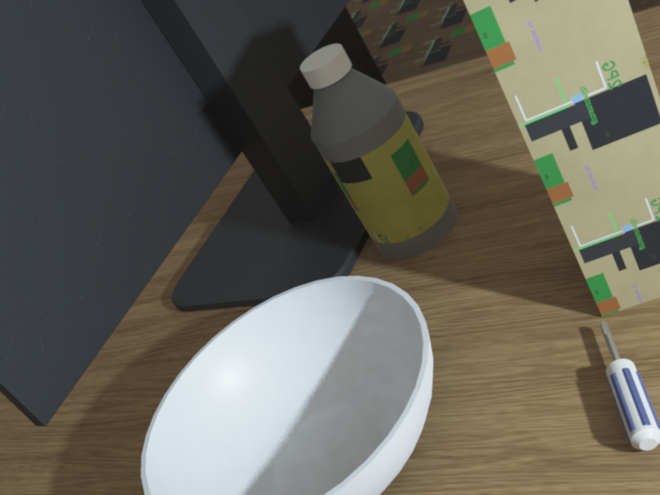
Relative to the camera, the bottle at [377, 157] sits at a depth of 54.6 cm.
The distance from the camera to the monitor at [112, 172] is 55 cm.
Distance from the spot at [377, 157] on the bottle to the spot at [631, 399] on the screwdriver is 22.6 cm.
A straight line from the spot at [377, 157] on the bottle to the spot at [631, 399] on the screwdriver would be 22.6 cm long.
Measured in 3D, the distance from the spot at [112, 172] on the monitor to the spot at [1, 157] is 7.8 cm.
